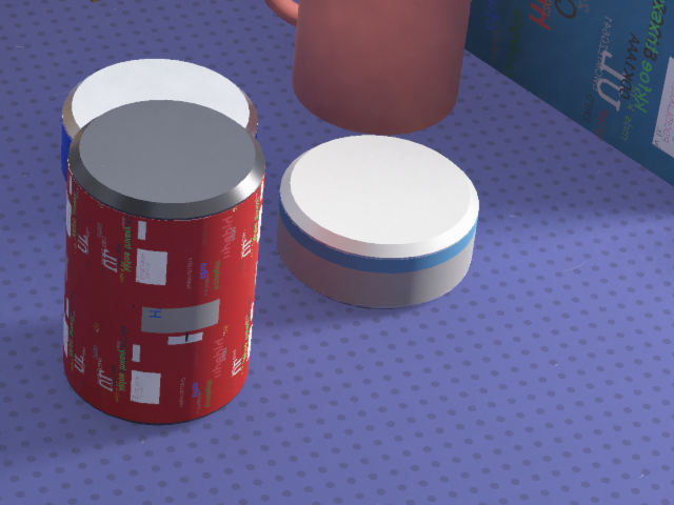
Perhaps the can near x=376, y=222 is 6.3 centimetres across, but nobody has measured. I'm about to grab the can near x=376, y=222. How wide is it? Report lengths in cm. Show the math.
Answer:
Distance ≈ 105.3 cm
Opposite edges: (278, 213), (475, 231)
Apparent span = √((475 - 278)² + (231 - 213)²) = 198 px
Focal length ≈ 2500 px
Real span = distance × apparent span / focal length = 105.3 × 198 / 2500 = 8.3 cm
